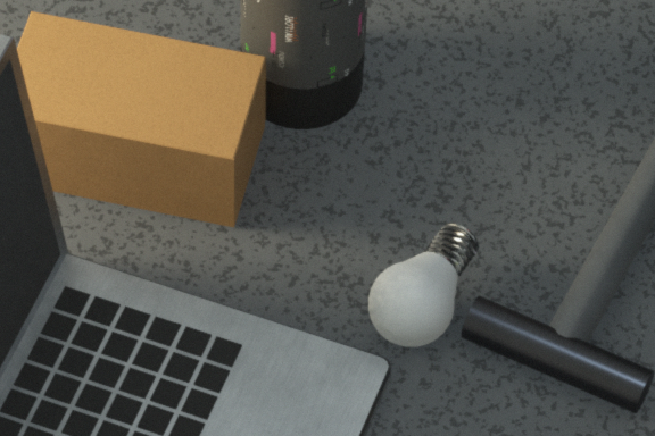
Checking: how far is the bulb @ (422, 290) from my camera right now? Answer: Roughly 1.56 meters from the viewpoint.
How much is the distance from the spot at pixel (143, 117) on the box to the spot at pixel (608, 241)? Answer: 0.28 meters
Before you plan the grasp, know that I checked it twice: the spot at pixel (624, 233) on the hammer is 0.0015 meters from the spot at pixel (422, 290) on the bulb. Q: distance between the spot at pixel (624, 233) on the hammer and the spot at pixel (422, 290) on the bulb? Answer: I think there's been a mix-up: it looks like 0.14 meters, not 0.0015 meters.
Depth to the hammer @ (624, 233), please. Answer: The camera is 1.62 meters from the hammer @ (624, 233).
